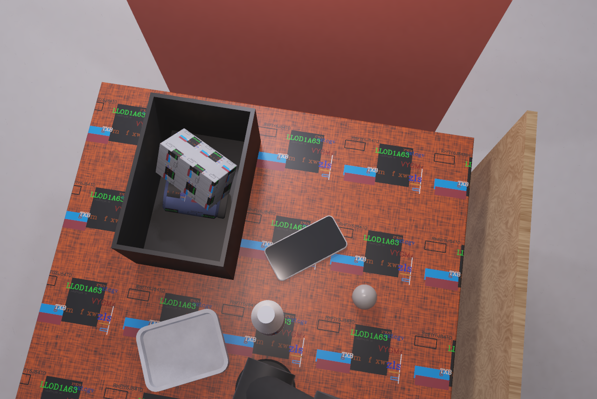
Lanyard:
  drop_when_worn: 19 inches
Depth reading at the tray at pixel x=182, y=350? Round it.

That's 45 inches.

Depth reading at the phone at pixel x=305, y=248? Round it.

About 47 inches.

